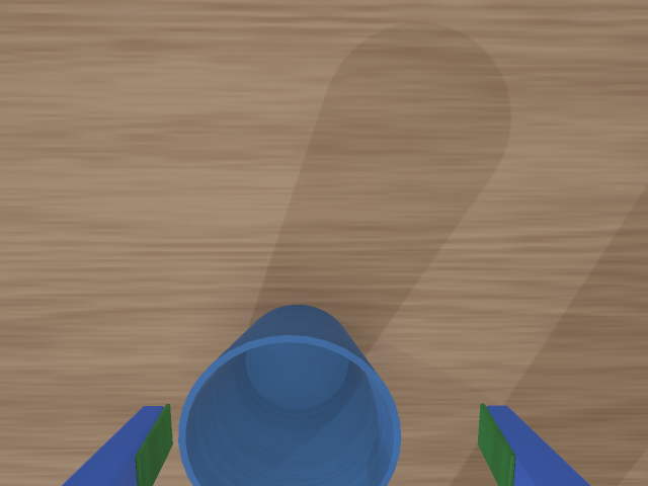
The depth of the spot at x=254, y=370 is 0.28 m.
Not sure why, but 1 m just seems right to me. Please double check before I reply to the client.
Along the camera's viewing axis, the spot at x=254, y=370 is 0.28 m out.
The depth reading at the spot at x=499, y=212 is 0.27 m.
